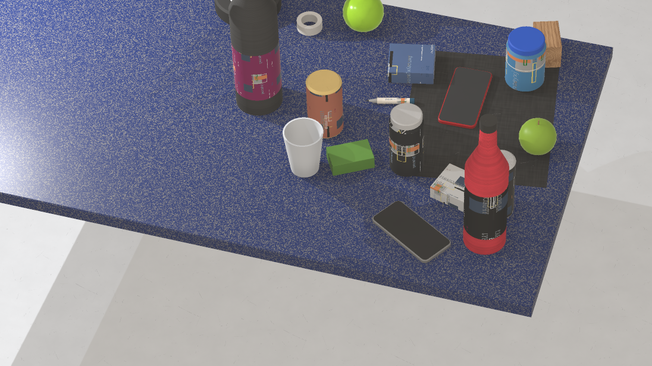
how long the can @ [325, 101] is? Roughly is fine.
13 centimetres.
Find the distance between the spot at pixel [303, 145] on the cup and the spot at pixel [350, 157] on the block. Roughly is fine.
11 centimetres.
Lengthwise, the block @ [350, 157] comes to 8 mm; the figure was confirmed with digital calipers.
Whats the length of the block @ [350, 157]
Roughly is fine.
About 8 centimetres, going by the photo. Is 8 mm a typo?
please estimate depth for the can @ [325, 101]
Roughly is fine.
386 centimetres.
